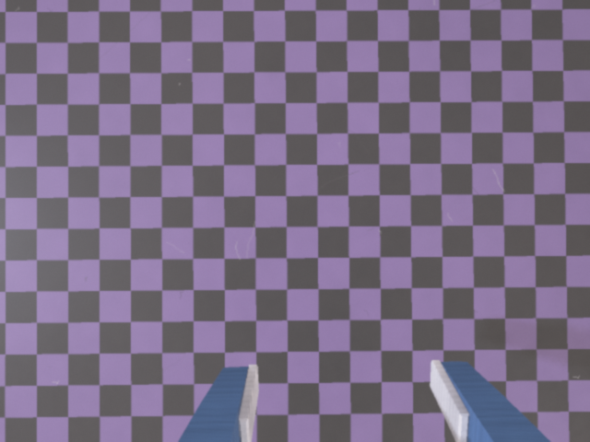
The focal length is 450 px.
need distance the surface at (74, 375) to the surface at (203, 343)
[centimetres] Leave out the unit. 5.7
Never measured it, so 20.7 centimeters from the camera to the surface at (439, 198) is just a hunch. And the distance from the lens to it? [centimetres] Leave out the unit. 19.4
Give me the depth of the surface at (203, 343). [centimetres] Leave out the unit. 19.3
